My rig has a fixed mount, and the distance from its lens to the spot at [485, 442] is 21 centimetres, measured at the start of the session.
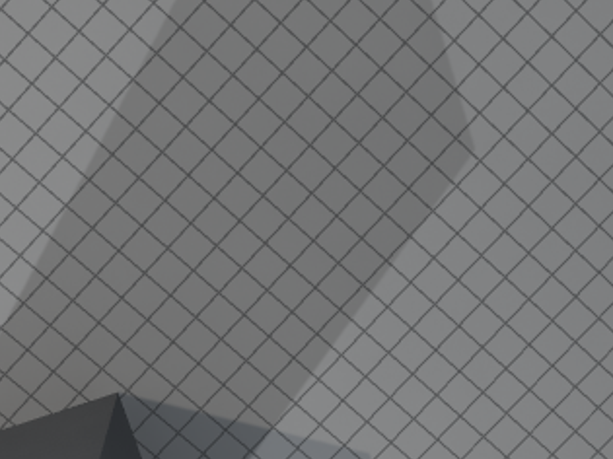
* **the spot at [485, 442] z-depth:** 21 centimetres.
